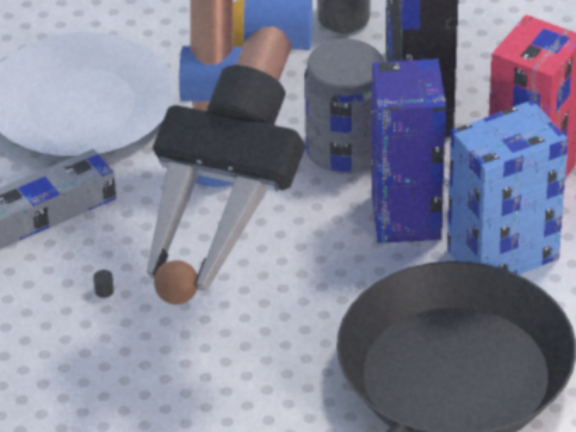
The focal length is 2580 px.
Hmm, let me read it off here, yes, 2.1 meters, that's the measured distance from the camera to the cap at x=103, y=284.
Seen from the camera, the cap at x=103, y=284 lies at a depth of 2.1 meters.
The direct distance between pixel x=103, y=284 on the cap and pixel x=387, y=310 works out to 0.23 meters.
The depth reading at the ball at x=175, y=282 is 1.92 meters.
